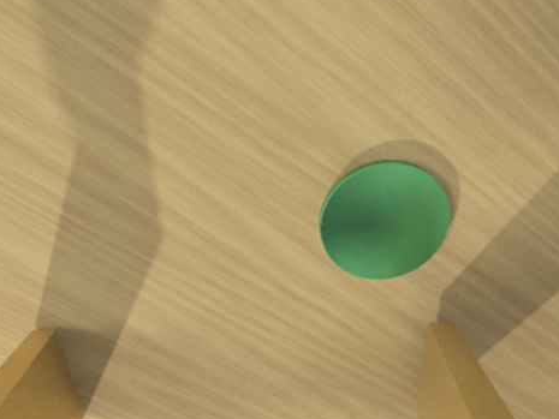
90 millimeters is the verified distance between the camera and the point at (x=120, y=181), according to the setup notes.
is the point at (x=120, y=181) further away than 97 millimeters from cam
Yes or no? no
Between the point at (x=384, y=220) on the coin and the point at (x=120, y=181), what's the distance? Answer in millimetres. 57
